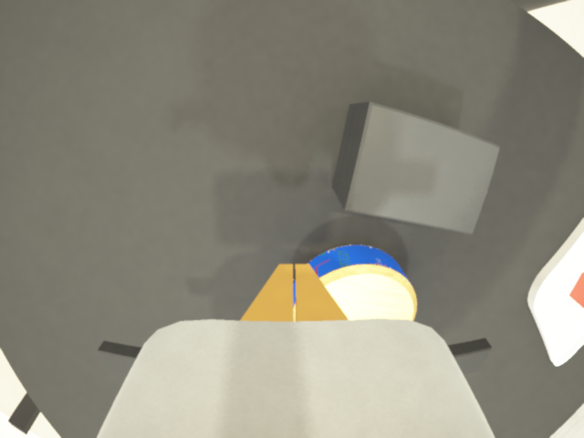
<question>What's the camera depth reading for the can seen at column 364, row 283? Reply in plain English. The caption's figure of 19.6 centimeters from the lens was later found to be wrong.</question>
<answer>Its depth is about 16.3 centimeters.</answer>
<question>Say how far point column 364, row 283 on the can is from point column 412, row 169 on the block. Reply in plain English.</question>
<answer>My estimate is 7.2 centimeters.</answer>
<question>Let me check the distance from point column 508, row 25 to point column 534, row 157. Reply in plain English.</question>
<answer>About 10.3 centimeters apart.</answer>
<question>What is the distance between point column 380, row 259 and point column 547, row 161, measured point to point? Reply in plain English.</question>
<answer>approx 17.1 centimeters</answer>
